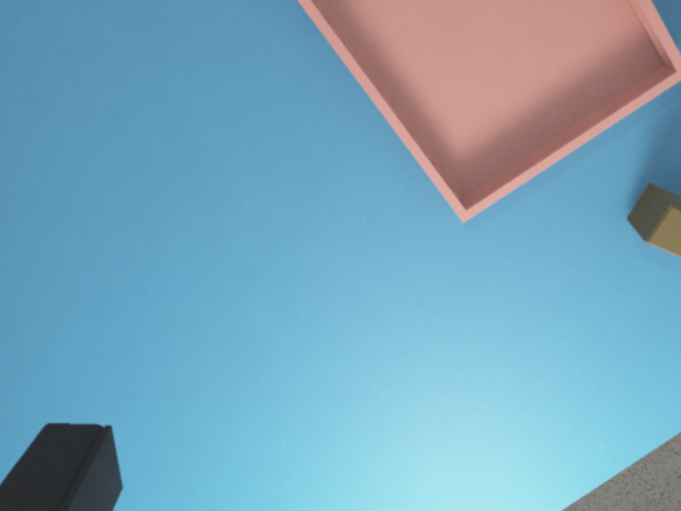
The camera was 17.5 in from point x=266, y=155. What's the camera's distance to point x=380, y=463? Depth: 21.6 in.
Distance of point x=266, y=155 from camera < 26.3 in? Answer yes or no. Yes
